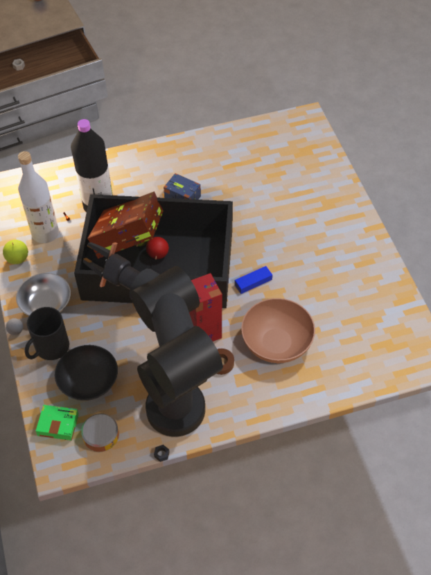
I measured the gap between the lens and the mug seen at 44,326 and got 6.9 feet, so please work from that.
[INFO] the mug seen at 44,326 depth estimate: 6.9 feet.
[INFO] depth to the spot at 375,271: 7.3 feet.
